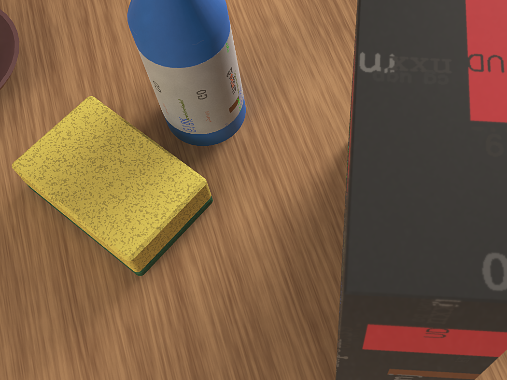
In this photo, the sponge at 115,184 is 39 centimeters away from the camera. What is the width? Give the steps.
Depth = 39.0 cm (as stated)
Edge pixels: (77, 226), (149, 137)
Span in the image = sqrt((149 - 77)**2 + (226 - 137)**2) = 114 px
Focal length ~ 670 px
Physical span = depth * span in the image / focal length = 39.0 * 114 / 670 = 6.6 cm
